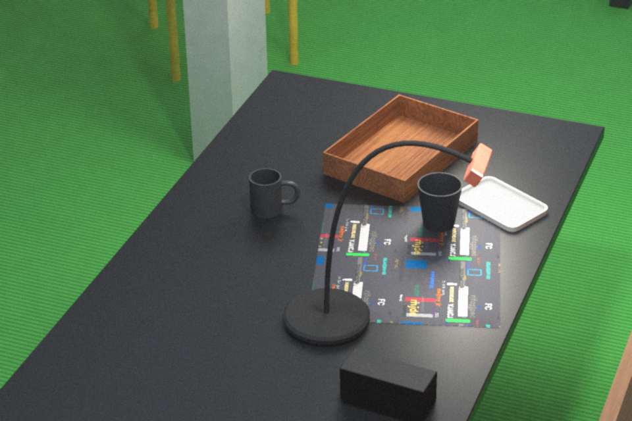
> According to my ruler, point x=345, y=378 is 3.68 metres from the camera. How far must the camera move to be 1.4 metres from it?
2.28 metres
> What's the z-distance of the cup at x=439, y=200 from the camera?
roughly 4.21 metres
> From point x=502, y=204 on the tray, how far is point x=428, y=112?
roughly 0.47 metres
